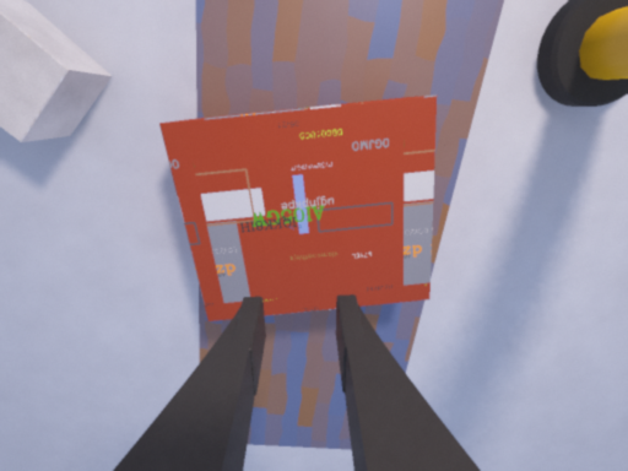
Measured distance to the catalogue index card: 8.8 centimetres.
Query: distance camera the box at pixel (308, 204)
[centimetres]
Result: 25.4 centimeters
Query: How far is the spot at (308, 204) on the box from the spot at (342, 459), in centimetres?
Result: 38.3 centimeters
